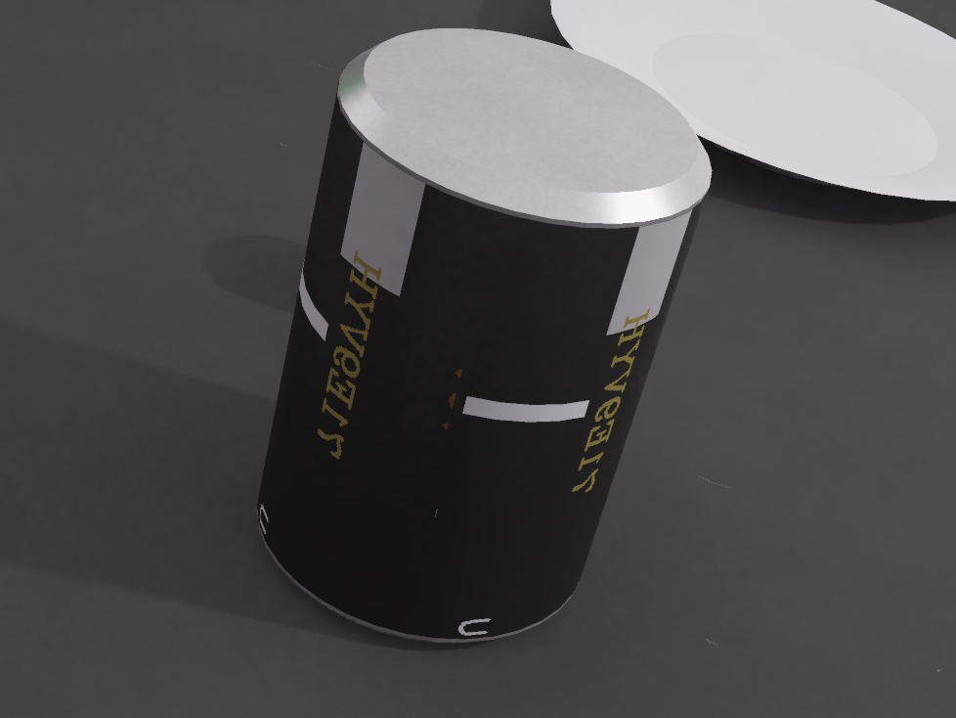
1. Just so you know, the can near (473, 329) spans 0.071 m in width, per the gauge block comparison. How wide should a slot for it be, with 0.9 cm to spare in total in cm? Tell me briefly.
That comes to 8 cm.
